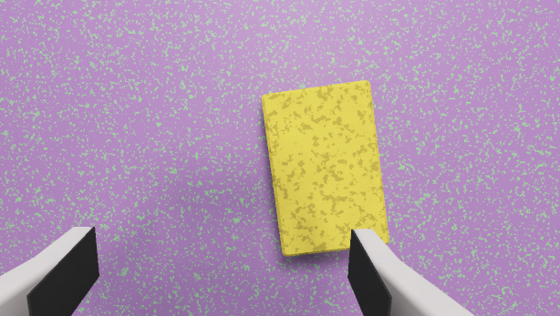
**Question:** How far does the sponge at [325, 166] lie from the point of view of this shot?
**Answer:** Roughly 22.5 centimeters.

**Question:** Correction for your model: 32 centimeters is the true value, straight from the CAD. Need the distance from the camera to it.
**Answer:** 32 centimeters.

